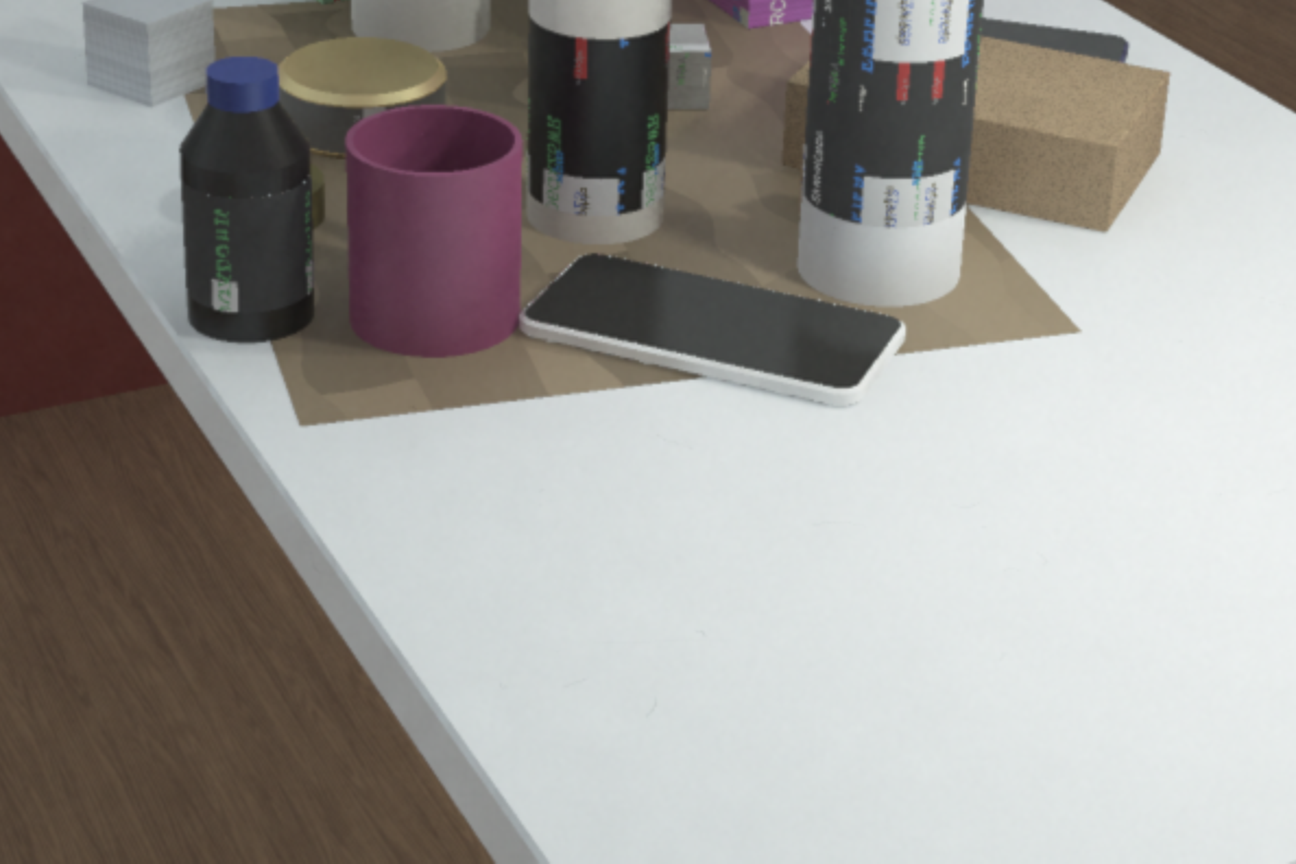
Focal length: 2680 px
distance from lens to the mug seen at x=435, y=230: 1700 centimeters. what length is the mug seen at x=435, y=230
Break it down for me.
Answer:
1700 centimeters can't be right, so I'll go by the picture.
Depth ≈ 116.5 cm
Endpoints: (433, 105), (433, 356)
Size in pixels = 356 - 105 = 251 px
True size = depth * size in pixels / focal length = 116.5 * 251 / 2680 = 10.9 cm
